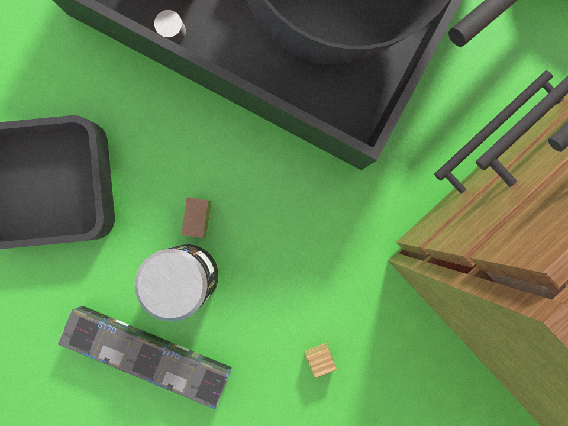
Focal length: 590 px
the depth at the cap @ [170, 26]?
0.673 m
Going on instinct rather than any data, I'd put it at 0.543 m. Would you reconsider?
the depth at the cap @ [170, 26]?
0.673 m
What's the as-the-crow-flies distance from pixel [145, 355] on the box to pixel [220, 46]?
0.373 m
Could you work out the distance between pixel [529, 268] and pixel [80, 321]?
0.513 m
